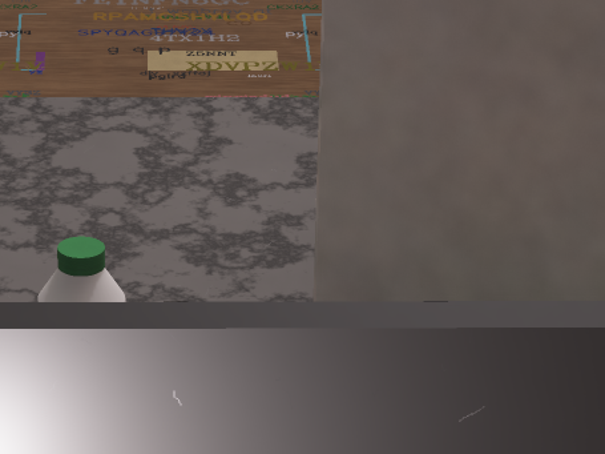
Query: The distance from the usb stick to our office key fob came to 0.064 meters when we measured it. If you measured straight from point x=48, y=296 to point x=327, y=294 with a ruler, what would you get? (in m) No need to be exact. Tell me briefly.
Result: The segment joining point x=48, y=296 and point x=327, y=294 has a length of 0.2 meters.
